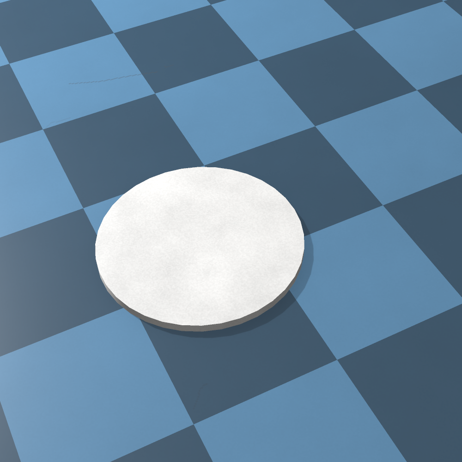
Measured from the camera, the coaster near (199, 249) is 13.2 inches away.
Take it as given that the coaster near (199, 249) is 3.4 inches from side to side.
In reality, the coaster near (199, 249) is 3.4 inches wide.
